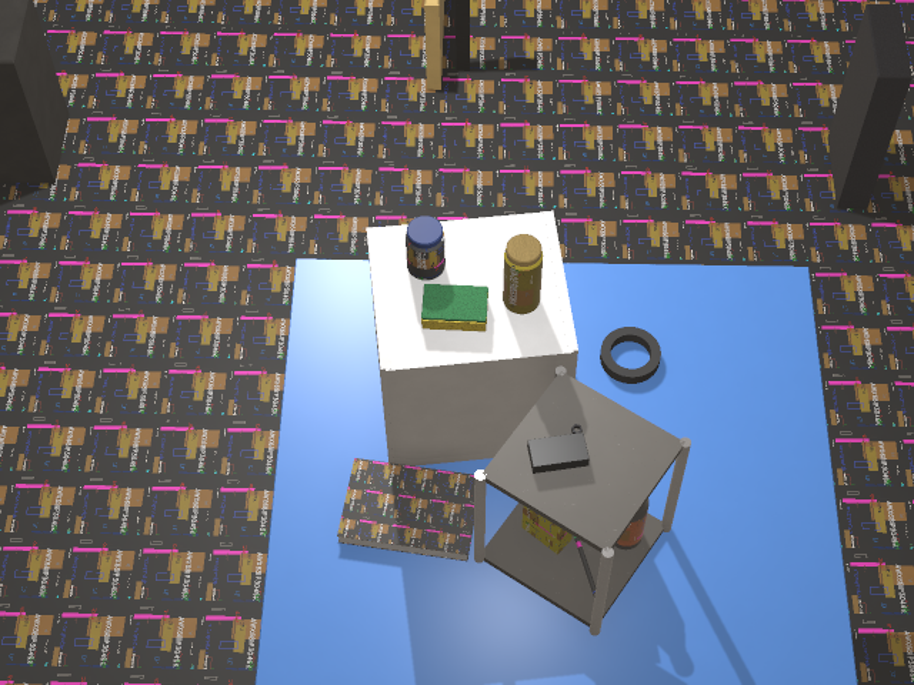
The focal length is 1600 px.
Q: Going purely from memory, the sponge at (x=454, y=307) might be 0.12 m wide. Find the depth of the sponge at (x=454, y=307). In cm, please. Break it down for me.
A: Real size ≈ 10.4 cm
Edge pixels: (423, 306), (486, 309)
Size in the image = √((486 - 423)² + (309 - 306)²) = 63 px
Distance from the camera = focal length × real size / size in the image = 1600 × 10.4 / 63 = 264.1 cm
